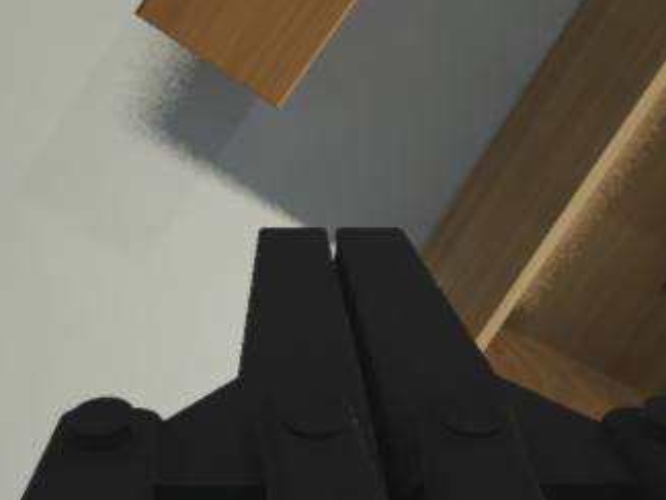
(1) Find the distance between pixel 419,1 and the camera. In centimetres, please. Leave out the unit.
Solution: 24.6
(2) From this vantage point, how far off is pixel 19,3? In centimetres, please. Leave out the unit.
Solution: 23
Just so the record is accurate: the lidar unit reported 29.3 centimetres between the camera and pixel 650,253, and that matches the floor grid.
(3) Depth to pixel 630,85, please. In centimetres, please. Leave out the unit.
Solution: 21.1
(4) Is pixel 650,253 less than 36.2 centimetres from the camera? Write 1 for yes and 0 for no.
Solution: 1
